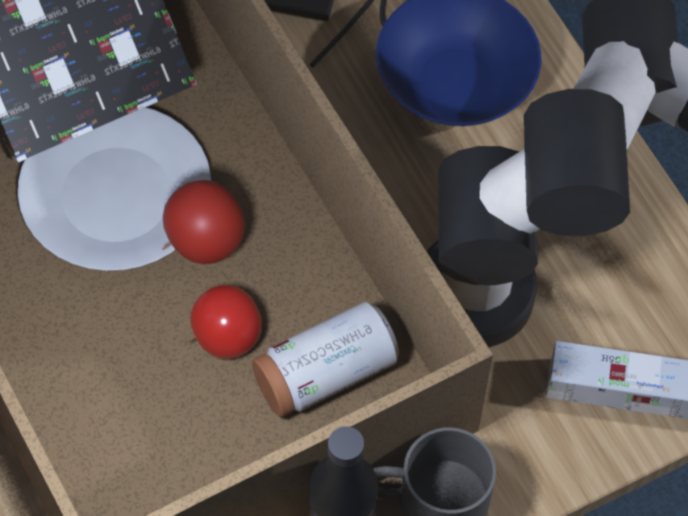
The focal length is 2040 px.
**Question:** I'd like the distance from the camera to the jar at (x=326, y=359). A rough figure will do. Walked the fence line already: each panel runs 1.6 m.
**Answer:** approx. 1.9 m

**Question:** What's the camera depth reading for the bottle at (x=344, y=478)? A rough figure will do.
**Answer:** approx. 1.7 m

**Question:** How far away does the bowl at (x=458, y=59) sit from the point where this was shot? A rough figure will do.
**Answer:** approx. 2.2 m

